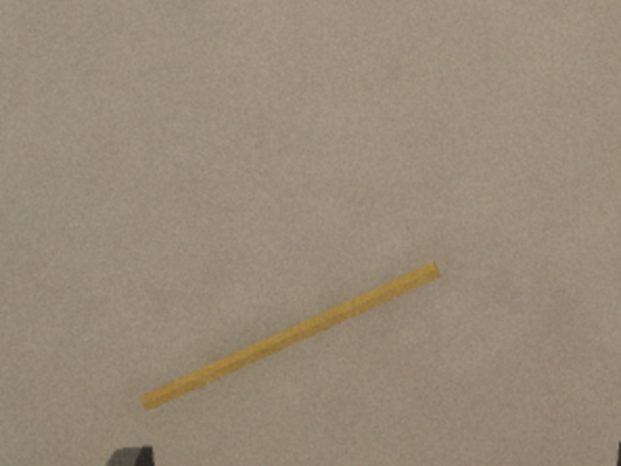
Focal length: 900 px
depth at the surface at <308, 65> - 17.9 cm
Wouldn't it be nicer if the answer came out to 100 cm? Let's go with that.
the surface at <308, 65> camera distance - 17.9 cm
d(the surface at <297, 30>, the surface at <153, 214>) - 5.1 cm
